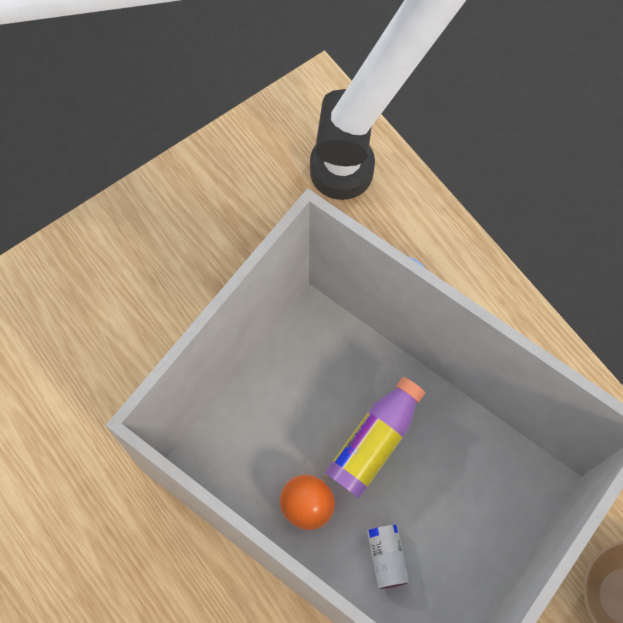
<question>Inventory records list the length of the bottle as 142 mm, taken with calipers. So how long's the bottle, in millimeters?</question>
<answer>142 mm</answer>
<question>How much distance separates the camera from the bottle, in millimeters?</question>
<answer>1094 mm</answer>
